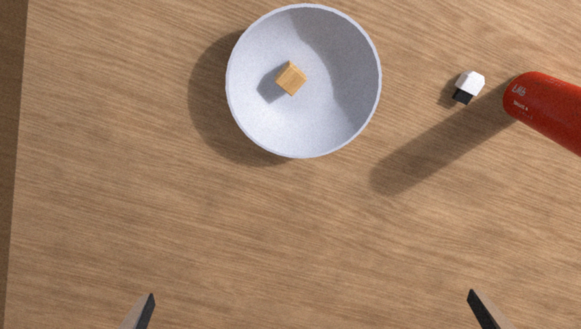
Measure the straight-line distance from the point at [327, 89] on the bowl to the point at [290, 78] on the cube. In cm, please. Around 5 centimetres, point to point.
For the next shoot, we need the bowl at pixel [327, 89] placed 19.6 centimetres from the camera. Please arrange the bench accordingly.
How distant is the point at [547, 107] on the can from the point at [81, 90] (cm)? About 46.6 centimetres apart.
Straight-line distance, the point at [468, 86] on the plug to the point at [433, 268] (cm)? Straight line: 27 centimetres.
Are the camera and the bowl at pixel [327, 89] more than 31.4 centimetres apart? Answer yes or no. Yes.
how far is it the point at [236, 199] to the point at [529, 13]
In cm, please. Straight line: 37.8 centimetres.
